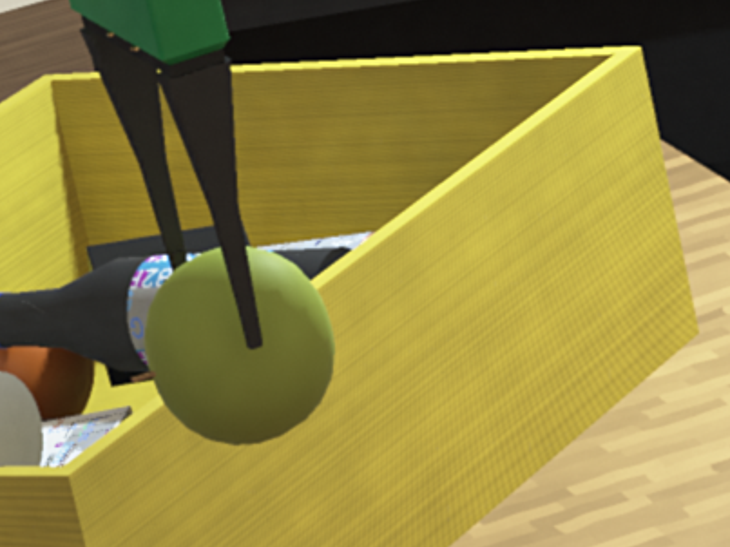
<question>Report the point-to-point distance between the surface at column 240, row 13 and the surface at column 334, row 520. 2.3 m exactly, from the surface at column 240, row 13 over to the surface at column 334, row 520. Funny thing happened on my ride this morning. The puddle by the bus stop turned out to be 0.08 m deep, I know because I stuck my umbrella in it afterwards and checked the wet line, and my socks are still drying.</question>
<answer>2.3 m</answer>
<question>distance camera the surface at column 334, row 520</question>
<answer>3.64 m</answer>
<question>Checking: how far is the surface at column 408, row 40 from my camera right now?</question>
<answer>6.09 m</answer>
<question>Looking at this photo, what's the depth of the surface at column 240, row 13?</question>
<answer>5.9 m</answer>
